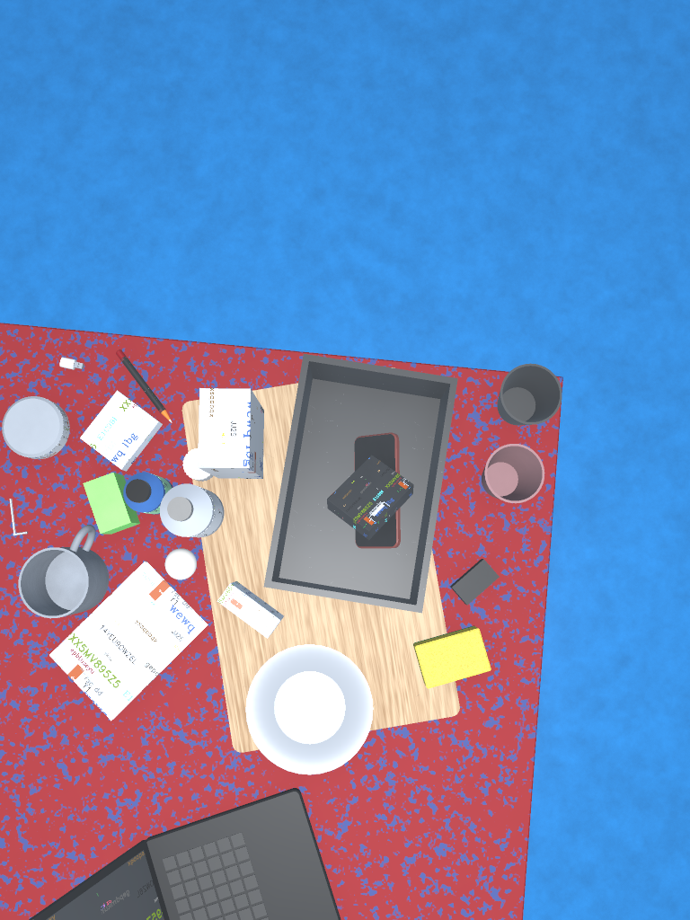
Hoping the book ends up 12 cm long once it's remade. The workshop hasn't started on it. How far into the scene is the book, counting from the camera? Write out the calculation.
Actual size ~ 18.1 cm
Edges: (80, 687), (176, 593)
Size in the image = sqrt((176 - 80)**2 + (687 - 593)**2) = 134 px
Focal length ~ 860 px
Distance from the camera = focal length * actual size / size in the image = 860 * 18.1 / 134 = 116.2 cm
